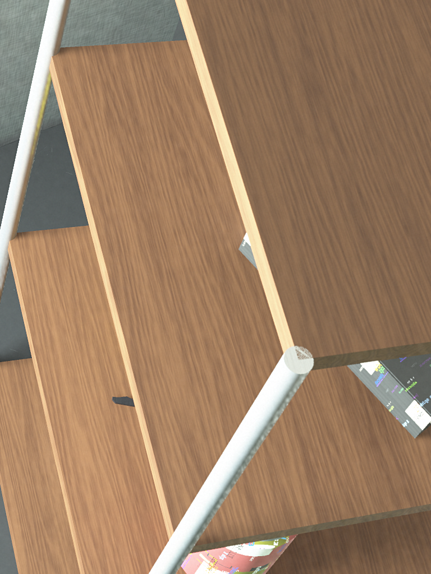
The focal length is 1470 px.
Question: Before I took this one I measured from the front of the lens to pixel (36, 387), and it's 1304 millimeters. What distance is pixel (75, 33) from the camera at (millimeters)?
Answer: 1356 millimeters.

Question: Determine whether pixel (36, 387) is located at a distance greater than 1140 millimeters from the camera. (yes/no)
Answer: Yes.

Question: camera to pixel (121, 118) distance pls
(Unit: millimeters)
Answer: 908 millimeters.

